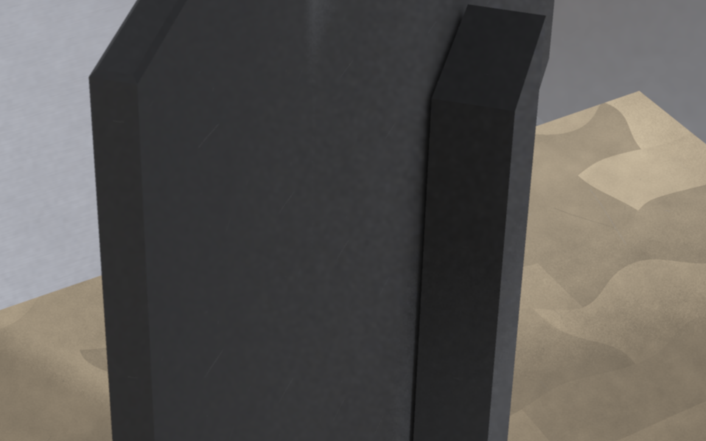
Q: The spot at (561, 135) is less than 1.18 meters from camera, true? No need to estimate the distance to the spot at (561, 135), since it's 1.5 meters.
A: No
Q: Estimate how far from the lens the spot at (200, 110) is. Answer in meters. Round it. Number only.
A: 0.5
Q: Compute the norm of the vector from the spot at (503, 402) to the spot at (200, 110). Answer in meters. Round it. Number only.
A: 0.52
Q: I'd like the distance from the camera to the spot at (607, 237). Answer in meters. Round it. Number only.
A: 1.41
